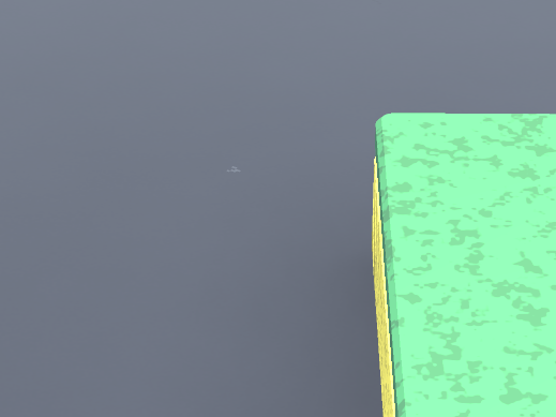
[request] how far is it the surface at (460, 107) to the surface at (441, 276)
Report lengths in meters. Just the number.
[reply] 0.111
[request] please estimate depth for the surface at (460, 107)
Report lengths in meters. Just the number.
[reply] 0.46
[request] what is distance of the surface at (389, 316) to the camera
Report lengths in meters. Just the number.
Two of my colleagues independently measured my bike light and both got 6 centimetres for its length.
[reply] 0.348
